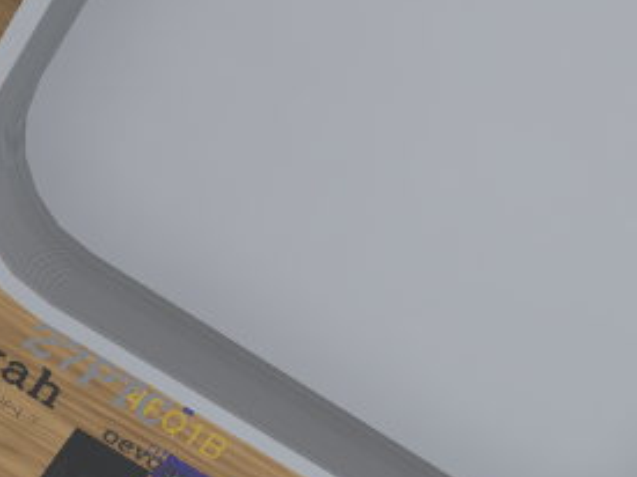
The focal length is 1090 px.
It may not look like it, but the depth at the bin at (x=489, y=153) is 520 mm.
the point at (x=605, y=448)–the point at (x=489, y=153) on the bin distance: 174 mm.
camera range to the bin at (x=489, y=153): 520 mm.
